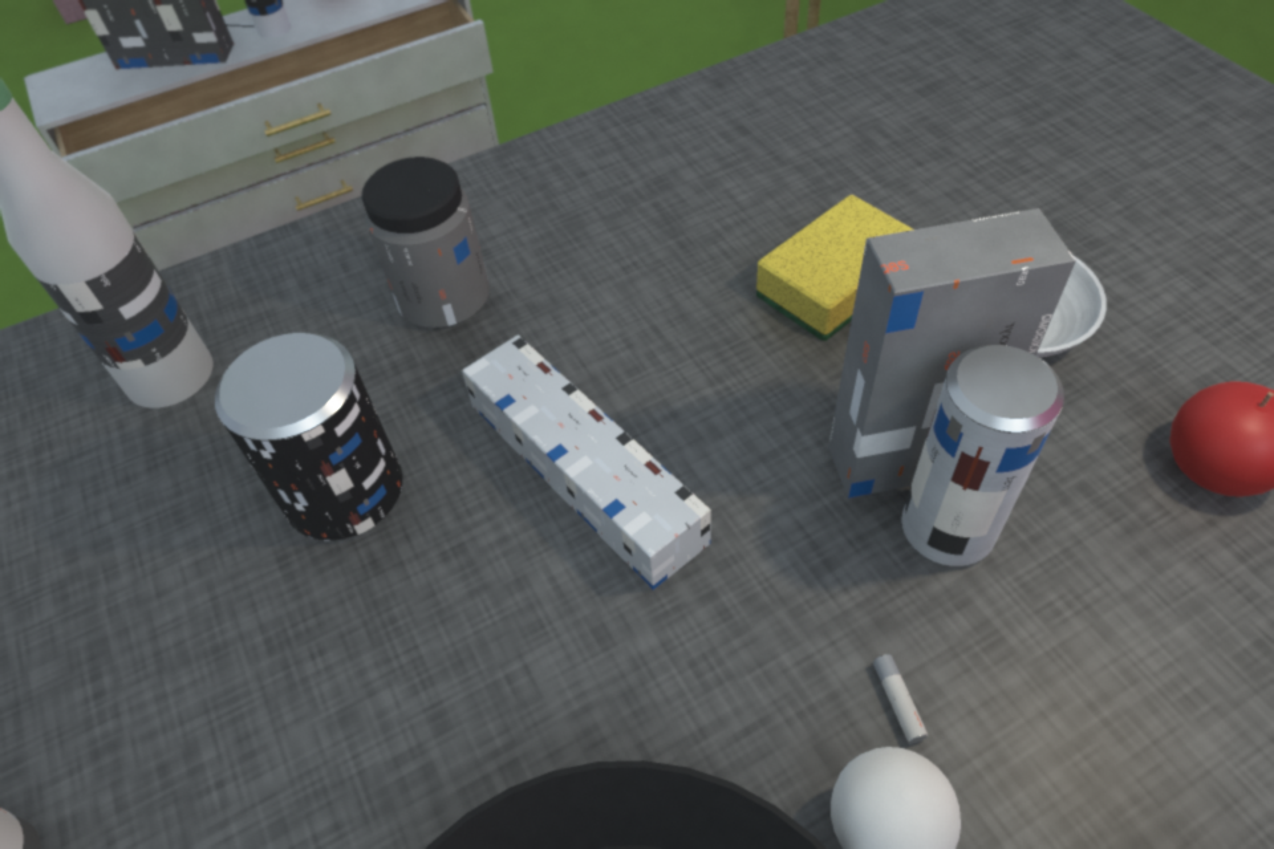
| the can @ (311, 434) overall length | 0.125 m |
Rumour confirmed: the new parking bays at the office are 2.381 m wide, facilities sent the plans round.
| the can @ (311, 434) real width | 0.07 m |
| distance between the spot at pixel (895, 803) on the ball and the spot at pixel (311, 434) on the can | 0.329 m |
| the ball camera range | 0.4 m |
